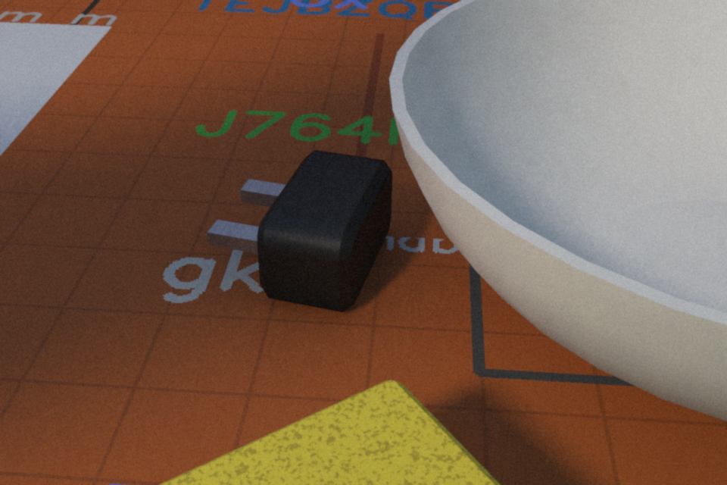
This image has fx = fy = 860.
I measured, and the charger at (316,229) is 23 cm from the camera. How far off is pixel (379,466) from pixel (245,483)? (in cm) 2.4
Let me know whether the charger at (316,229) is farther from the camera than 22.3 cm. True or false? true
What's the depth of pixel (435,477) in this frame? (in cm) 15.5
